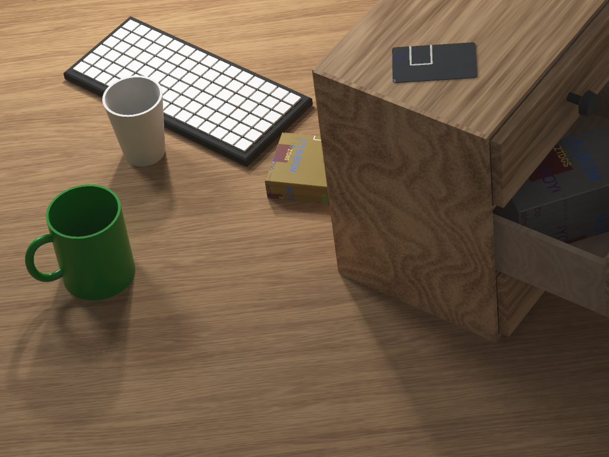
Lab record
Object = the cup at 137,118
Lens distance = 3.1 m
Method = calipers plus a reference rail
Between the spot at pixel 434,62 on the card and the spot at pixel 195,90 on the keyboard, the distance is 0.68 m.
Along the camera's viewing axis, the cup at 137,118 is 3.1 m out.
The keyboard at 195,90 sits 3.27 m from the camera.
